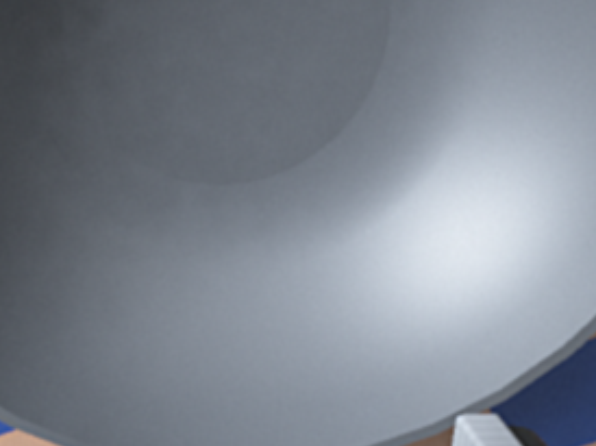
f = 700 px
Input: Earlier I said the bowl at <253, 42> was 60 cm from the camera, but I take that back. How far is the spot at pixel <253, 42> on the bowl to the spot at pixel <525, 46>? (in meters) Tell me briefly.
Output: That's roughly 0.059 metres.
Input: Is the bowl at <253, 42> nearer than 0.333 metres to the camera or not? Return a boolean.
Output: True
